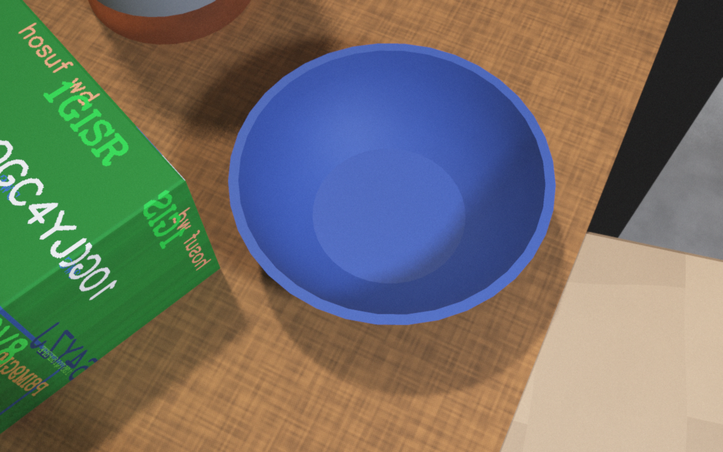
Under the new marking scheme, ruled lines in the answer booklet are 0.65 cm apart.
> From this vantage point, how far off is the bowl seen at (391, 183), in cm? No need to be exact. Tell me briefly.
Around 26 cm.
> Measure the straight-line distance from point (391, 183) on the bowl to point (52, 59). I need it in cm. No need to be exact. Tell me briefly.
approx 11 cm
